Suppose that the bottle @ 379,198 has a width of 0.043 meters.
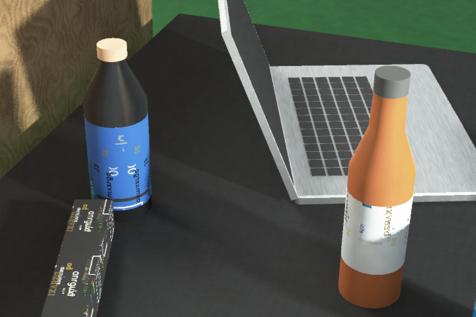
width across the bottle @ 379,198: 0.043 meters
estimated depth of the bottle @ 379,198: 0.573 meters
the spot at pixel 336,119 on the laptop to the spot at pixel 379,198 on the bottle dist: 0.273 meters
